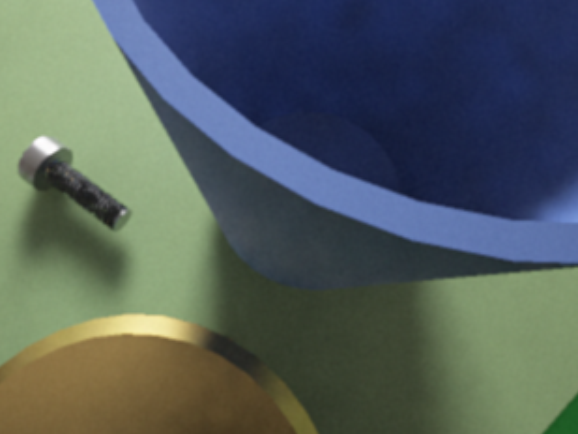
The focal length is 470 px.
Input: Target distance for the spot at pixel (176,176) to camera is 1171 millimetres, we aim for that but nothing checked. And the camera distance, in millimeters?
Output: 141 millimeters
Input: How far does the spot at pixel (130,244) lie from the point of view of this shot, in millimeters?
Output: 133 millimeters
